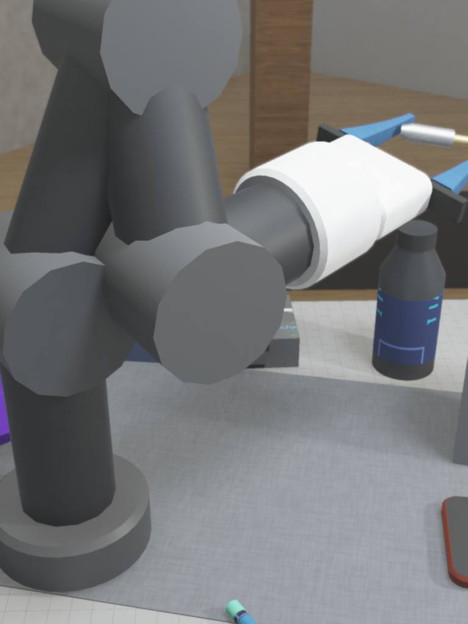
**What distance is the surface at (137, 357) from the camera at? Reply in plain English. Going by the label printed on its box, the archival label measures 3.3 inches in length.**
Relative to the camera, the surface at (137, 357) sits at a depth of 28.4 inches.

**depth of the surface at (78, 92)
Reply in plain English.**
The depth of the surface at (78, 92) is 16.2 inches.

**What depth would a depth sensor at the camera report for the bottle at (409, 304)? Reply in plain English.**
Measured from the camera, the bottle at (409, 304) is 26.2 inches away.

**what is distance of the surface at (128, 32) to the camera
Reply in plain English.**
The surface at (128, 32) sits 15.2 inches from the camera.

